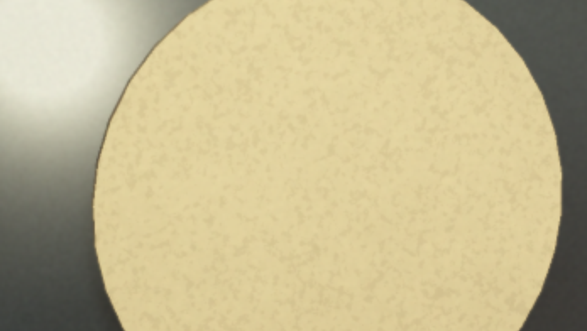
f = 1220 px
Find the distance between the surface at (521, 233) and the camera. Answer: 22.6 cm
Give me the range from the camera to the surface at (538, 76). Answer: 22.7 cm
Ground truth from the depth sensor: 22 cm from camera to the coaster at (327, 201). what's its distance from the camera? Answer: 22 cm
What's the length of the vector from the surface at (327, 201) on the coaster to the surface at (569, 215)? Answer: 4.9 cm
